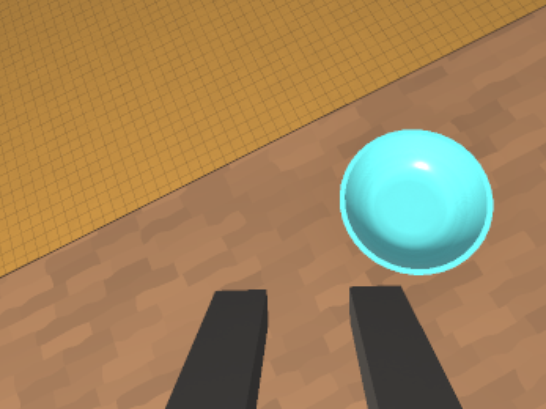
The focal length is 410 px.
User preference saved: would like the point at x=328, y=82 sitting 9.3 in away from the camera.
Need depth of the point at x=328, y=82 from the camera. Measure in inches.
around 51.6 in

